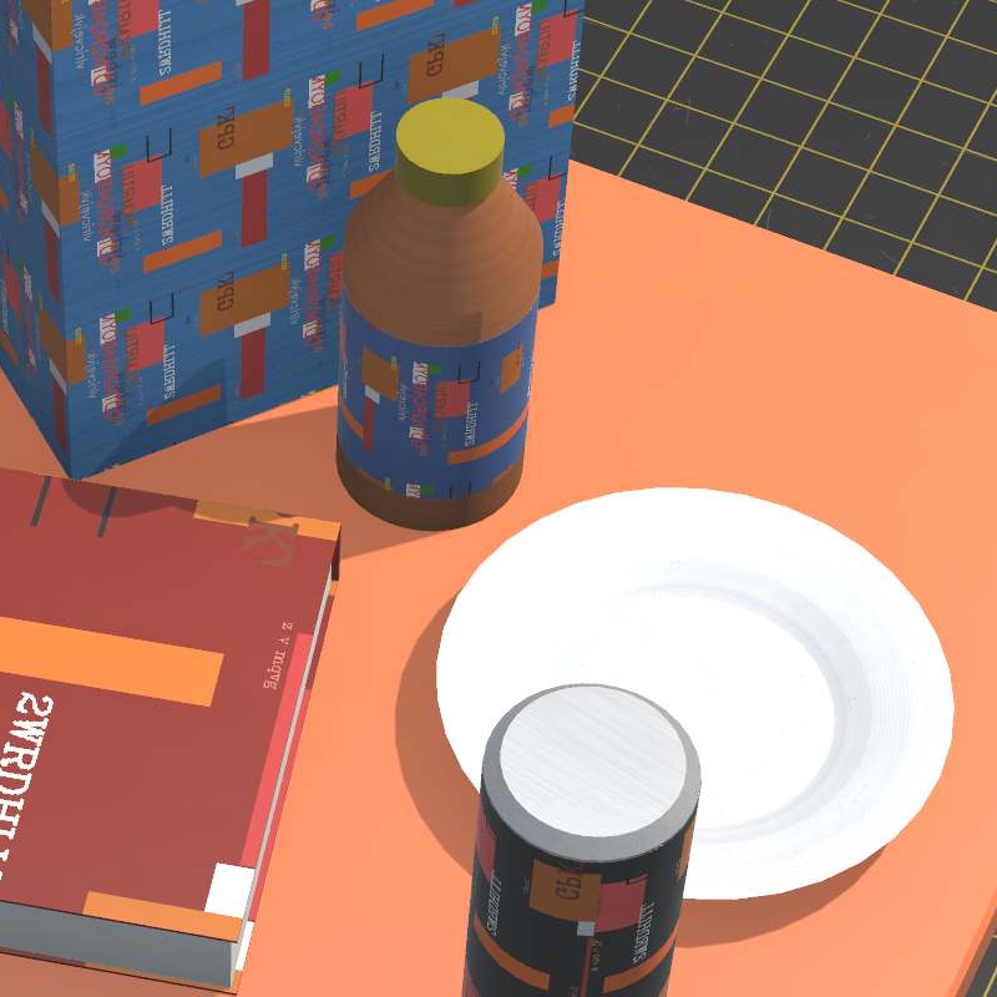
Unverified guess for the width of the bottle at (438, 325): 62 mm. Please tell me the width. 55 mm
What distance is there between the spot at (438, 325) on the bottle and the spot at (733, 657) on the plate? 133 mm
